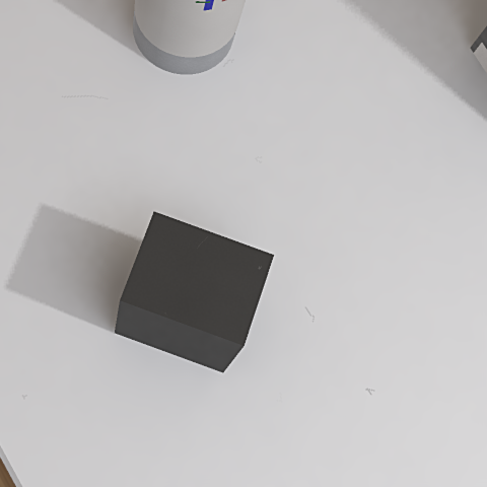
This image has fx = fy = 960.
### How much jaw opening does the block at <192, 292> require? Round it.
approx. 4 centimetres

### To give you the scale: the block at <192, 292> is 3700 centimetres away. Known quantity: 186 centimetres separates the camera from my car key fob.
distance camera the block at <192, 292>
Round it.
It looks closer to 33 centimetres, so I'd double-check that 3700 centimetres.

